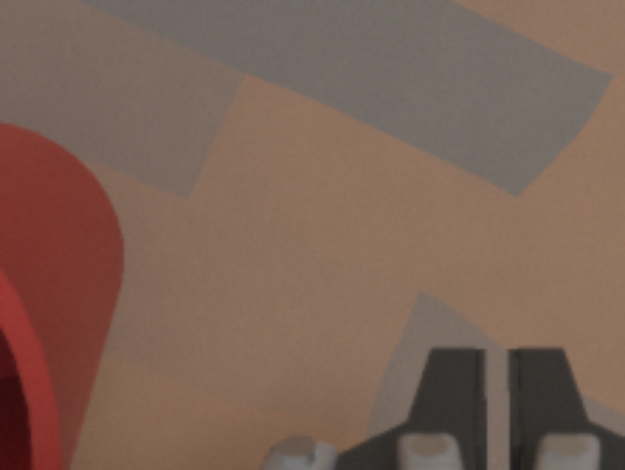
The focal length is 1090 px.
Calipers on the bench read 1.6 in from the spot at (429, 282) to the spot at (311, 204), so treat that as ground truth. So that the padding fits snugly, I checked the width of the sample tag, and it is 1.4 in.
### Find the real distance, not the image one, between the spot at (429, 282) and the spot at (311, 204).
I get 1.6 in.

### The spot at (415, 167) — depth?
It's 12 in away.

